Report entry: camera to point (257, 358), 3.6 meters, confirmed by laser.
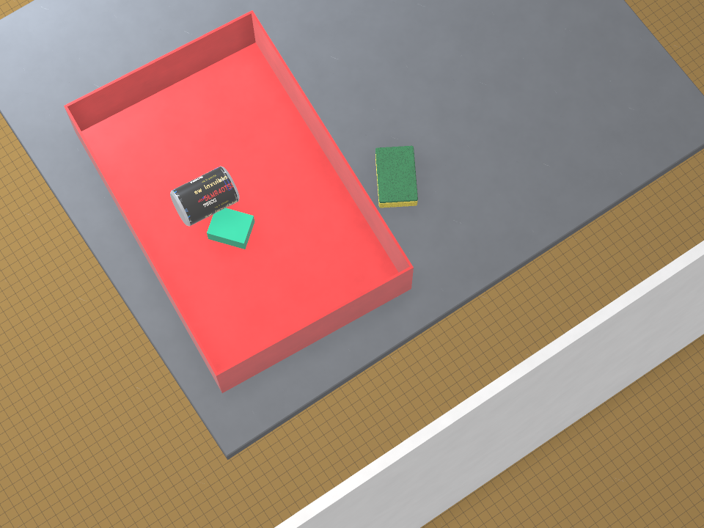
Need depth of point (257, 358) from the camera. 3.6 meters
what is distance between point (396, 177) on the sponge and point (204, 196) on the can 0.5 meters
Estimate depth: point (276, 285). 3.8 meters
